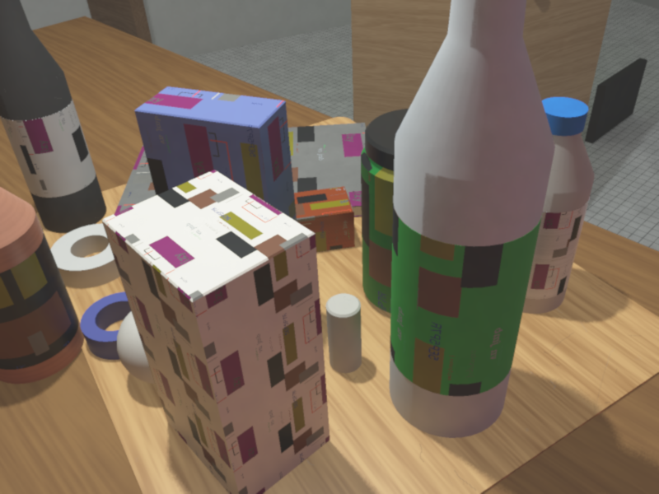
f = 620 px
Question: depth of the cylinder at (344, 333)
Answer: About 40.4 cm from the camera.

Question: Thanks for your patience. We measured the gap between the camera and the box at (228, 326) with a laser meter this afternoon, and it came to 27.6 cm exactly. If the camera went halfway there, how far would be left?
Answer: It works out to 13.8 cm.

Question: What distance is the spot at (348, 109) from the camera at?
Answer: Depth: 246.8 cm.

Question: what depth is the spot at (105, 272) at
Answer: 51.2 cm from the camera.

